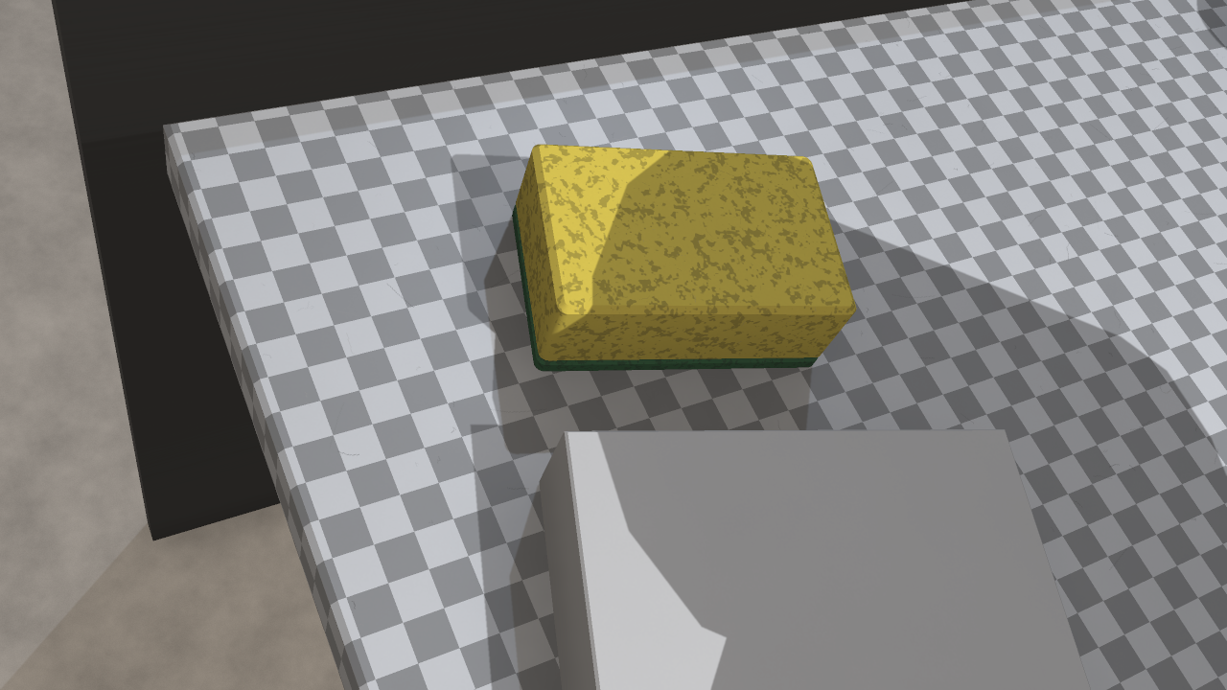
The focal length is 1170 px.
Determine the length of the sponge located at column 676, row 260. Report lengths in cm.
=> Approximately 10.6 cm.
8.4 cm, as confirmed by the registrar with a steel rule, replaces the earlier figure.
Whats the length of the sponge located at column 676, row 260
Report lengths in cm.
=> 8.4 cm.
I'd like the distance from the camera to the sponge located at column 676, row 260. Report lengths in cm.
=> Approximately 29.2 cm.
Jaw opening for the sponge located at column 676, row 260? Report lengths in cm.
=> Approximately 5.8 cm.
